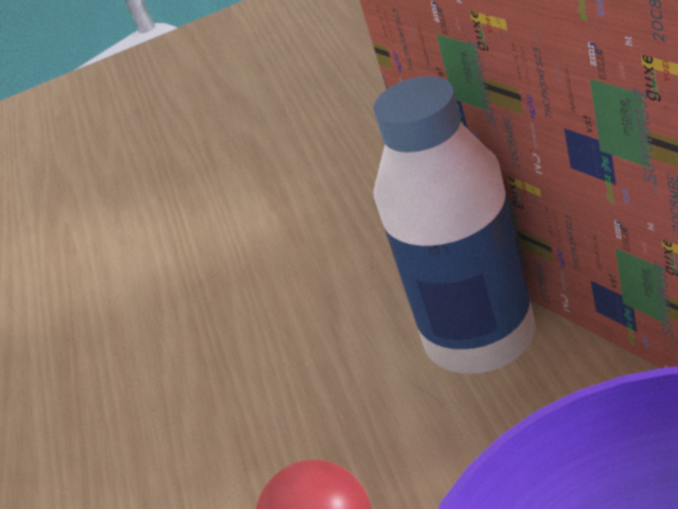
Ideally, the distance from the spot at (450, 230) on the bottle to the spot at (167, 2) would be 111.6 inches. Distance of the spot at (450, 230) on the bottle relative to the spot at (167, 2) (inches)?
It's about 105.5 inches.
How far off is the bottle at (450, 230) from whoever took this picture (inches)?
About 14.6 inches from the camera.
